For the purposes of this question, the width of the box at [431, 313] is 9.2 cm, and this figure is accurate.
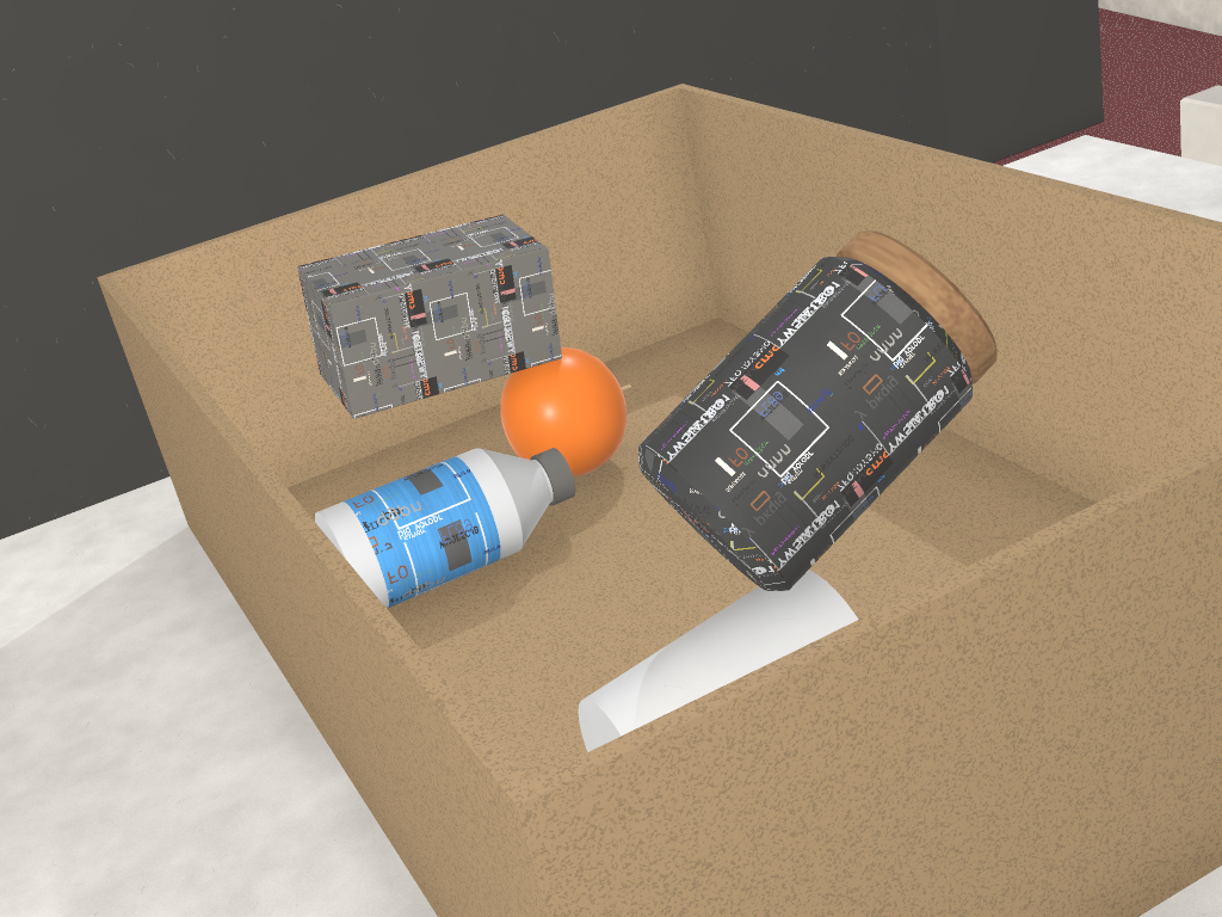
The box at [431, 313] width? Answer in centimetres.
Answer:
9.2 cm, going by the figure you gave.
